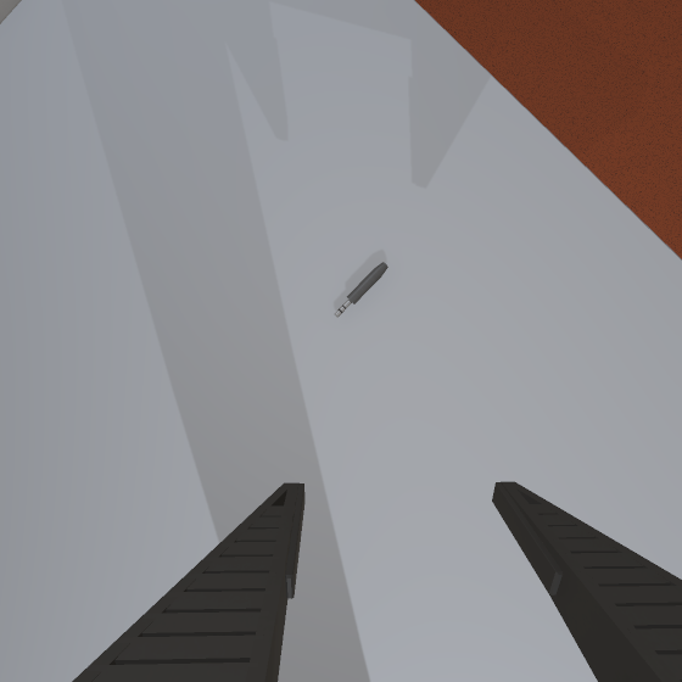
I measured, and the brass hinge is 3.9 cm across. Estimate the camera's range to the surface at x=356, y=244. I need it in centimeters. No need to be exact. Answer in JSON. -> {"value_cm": 21}
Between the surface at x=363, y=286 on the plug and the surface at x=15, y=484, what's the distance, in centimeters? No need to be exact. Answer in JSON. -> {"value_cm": 34}
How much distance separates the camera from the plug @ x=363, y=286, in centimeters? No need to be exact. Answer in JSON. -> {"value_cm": 20}
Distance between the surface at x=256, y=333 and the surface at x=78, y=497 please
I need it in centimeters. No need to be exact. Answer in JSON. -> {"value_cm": 20}
